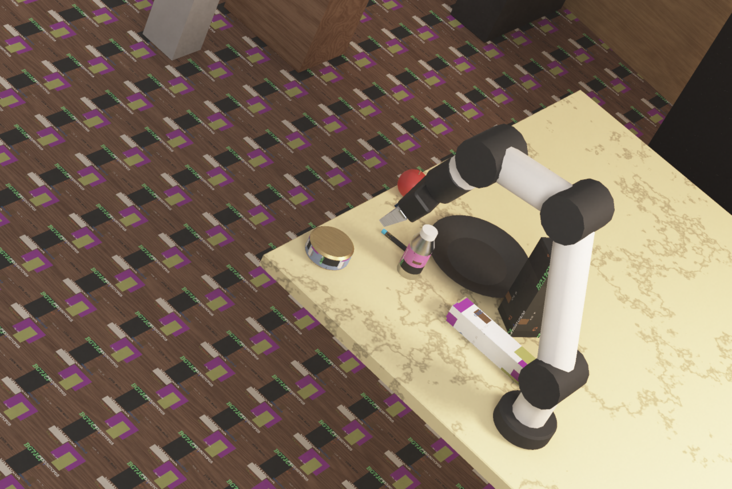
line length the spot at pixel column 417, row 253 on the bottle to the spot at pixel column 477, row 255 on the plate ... 0.2 meters.
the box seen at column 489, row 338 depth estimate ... 3.01 meters.
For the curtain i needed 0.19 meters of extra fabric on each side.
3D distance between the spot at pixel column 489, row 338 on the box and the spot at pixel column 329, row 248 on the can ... 0.33 meters.
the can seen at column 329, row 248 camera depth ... 3.03 meters.
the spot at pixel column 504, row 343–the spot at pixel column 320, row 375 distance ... 1.08 meters.
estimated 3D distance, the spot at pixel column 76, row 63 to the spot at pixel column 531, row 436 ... 2.11 meters.
